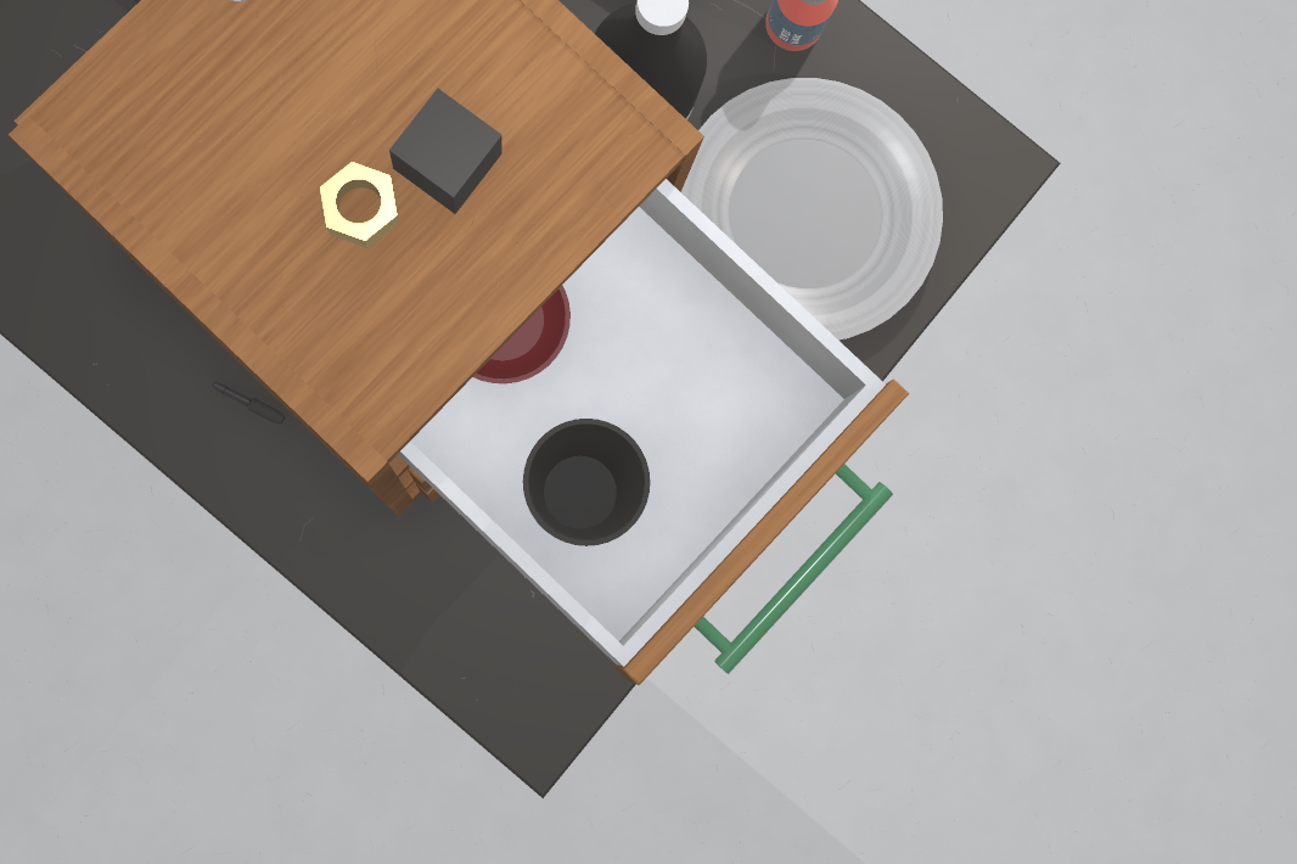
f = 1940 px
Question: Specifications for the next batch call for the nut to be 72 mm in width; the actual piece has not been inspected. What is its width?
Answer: About 38 mm.

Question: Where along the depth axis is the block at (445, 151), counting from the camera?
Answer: About 1029 mm.

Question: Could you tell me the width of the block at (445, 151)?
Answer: About 48 mm.

